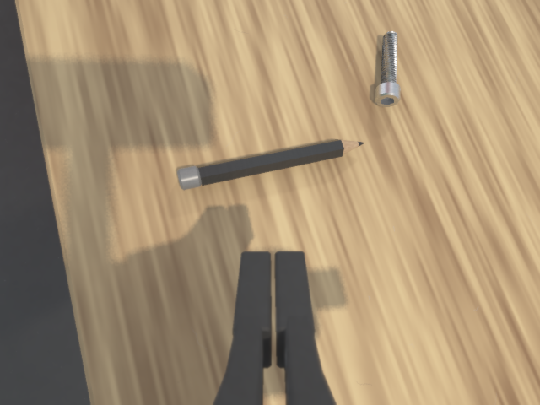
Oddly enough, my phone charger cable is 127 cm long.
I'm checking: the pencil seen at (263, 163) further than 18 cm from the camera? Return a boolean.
False

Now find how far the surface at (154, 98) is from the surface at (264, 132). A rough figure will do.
The distance is about 5 cm.

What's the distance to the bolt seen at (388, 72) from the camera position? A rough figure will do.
18 cm.

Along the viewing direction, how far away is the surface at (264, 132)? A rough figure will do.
Roughly 17 cm.

